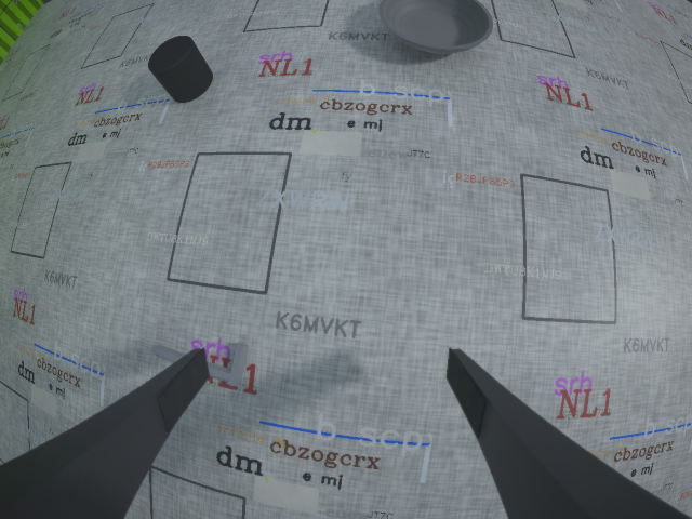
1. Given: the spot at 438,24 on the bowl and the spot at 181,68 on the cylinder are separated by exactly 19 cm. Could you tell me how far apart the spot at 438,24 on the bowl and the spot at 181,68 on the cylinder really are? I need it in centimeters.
19 cm, going by the figure you gave.
